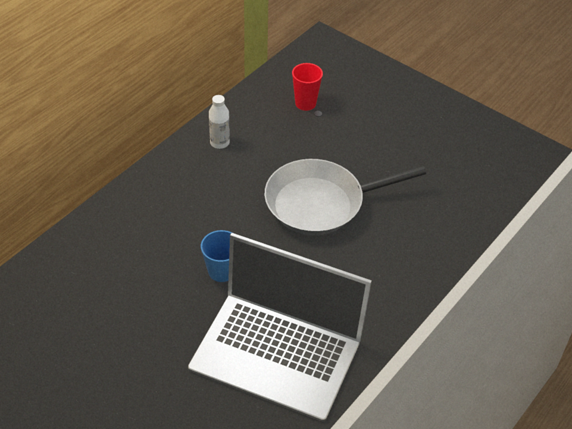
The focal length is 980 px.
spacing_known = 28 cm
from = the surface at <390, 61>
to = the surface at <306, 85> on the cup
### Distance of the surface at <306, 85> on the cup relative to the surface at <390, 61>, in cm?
28

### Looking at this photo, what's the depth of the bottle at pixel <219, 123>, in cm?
198

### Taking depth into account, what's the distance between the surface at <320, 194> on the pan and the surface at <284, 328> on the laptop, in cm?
34

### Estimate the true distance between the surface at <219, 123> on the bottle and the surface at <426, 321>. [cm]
89

